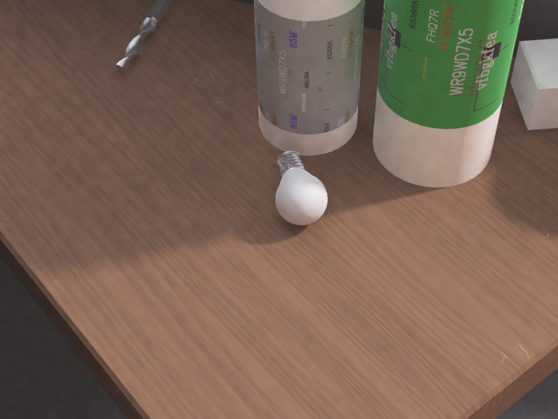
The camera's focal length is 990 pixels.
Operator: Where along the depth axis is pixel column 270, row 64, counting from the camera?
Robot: 46 centimeters
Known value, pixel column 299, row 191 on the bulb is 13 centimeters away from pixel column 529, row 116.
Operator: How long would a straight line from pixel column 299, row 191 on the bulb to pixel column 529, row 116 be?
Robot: 13 centimeters
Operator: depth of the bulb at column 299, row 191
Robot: 44 centimeters
